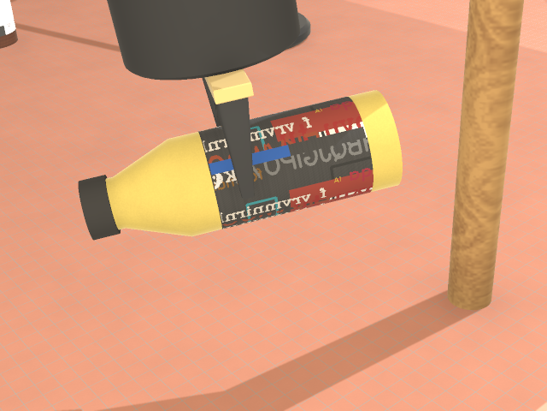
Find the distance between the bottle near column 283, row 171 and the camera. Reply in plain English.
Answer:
Somewhere near 38 centimetres.
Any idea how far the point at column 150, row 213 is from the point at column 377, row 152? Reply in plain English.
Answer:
They're about 11.2 centimetres apart.
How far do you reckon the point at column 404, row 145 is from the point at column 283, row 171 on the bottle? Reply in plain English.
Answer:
Roughly 36.3 centimetres.
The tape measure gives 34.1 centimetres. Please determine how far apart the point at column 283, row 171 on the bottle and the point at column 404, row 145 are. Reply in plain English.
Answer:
34.1 centimetres, as you mentioned.
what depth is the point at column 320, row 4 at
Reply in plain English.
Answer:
The camera is 107.3 centimetres from the point at column 320, row 4.
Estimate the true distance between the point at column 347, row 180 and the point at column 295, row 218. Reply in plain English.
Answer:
I get 21.7 centimetres.
